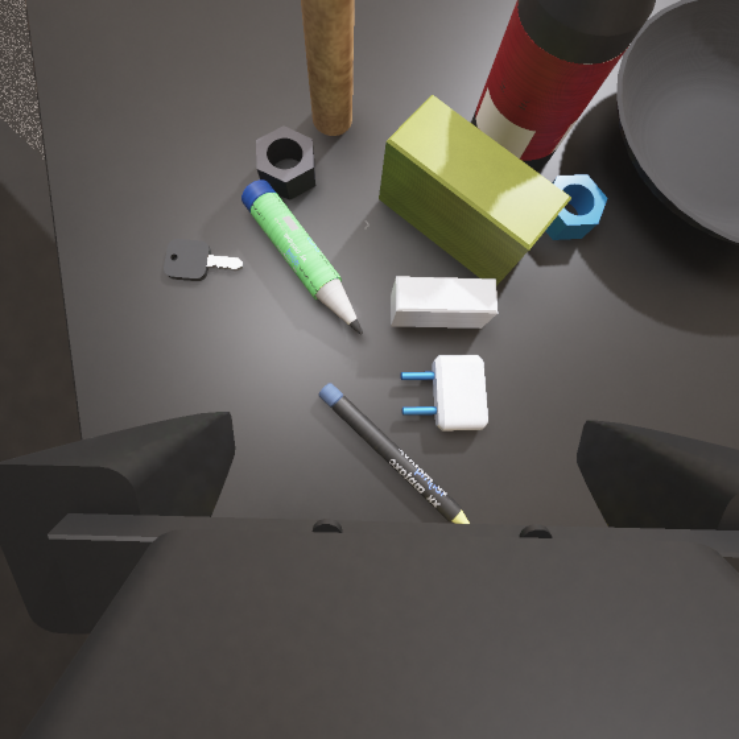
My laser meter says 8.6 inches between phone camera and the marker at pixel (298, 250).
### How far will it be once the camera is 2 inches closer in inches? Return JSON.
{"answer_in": 6.6}

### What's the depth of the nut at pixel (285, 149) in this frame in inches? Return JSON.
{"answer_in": 9.5}

